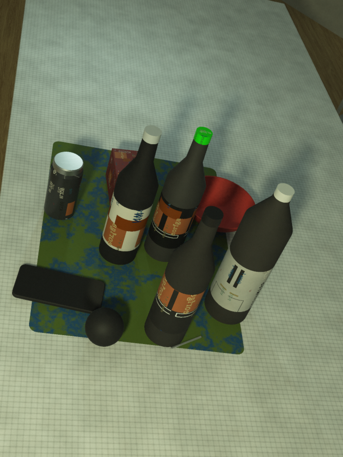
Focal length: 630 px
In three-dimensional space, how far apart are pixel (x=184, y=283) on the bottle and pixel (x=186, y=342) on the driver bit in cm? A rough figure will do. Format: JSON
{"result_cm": 18}
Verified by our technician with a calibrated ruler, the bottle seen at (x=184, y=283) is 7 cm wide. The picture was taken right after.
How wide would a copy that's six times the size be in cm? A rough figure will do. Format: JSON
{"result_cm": 42}
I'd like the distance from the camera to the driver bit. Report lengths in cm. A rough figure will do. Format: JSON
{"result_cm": 109}
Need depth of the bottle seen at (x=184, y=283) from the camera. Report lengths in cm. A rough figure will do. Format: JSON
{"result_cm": 97}
